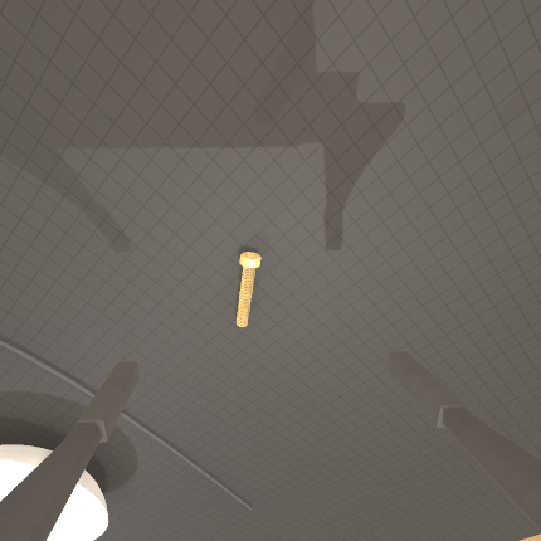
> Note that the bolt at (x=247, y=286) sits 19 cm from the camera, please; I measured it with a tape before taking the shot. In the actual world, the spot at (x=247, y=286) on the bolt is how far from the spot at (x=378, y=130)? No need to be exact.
11 cm
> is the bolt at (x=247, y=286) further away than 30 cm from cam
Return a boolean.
False
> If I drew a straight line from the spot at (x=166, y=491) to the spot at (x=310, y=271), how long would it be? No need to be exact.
Straight line: 30 cm.
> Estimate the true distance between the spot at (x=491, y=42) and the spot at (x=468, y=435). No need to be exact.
I get 17 cm.
